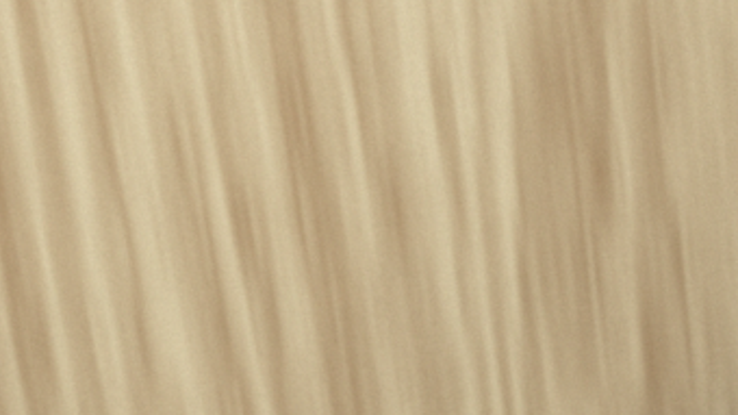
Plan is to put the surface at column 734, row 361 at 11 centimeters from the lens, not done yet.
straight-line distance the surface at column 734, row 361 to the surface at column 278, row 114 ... 6.8 centimeters
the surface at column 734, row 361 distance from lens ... 13.5 centimeters
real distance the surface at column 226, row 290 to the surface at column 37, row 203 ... 2.6 centimeters
